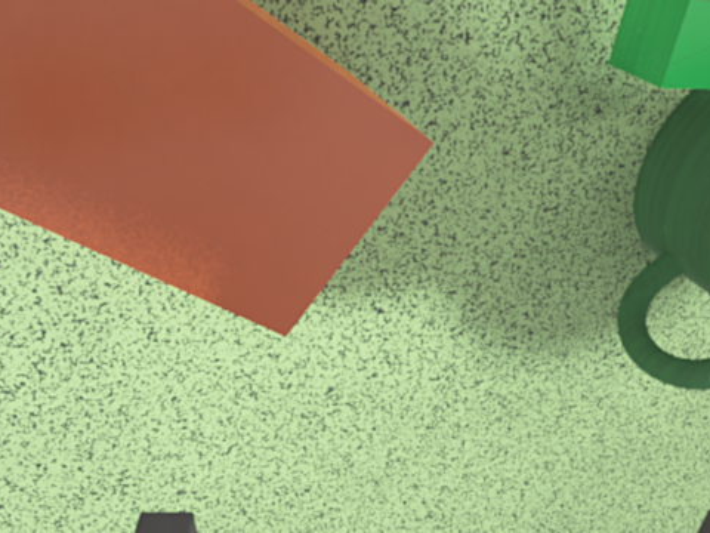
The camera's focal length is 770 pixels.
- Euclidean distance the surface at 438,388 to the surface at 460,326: 0.029 m
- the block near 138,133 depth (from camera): 0.154 m
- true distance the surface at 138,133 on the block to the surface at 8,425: 0.134 m
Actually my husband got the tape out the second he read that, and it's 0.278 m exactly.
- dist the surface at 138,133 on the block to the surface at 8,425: 0.278 m
